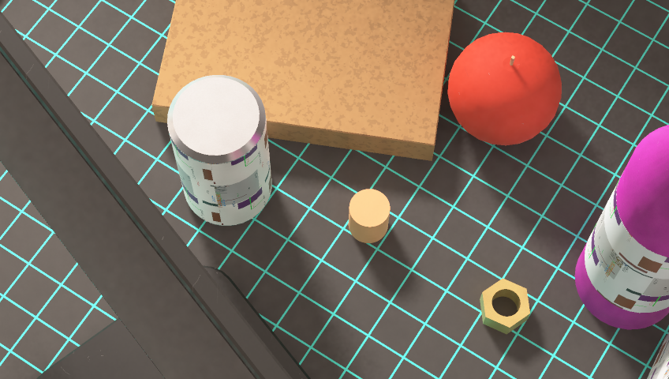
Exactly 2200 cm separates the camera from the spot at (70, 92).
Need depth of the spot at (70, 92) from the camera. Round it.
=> That 2200 cm doesn't fit this picture. I'd estimate 103 cm.
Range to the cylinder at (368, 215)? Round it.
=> 96 cm
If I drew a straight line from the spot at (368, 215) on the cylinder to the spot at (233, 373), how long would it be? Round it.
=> 48 cm
